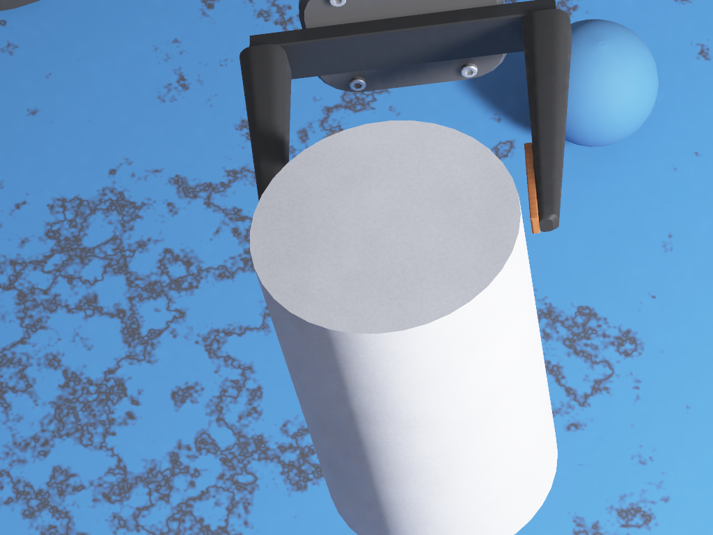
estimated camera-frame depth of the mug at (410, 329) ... 17.3 inches
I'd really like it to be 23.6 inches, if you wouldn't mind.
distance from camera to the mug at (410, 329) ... 17.3 inches
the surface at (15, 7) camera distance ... 35.9 inches
